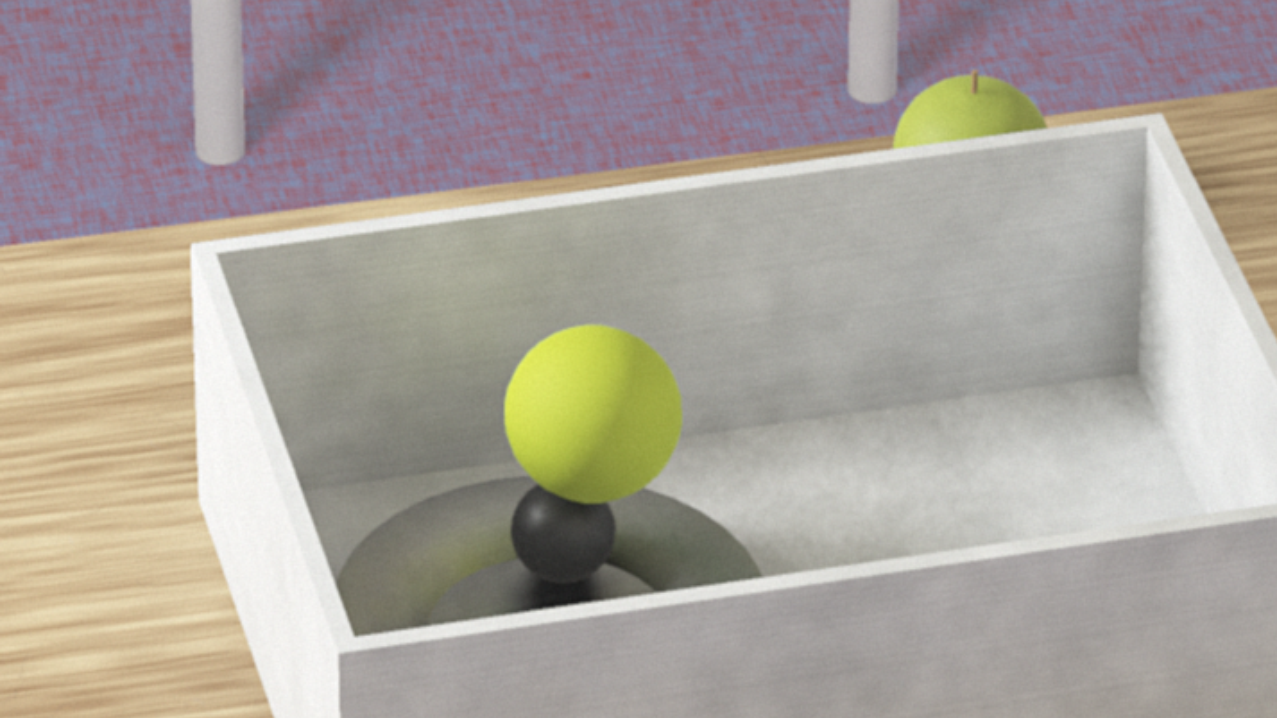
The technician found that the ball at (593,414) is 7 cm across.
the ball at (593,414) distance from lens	382 cm
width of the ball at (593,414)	7 cm
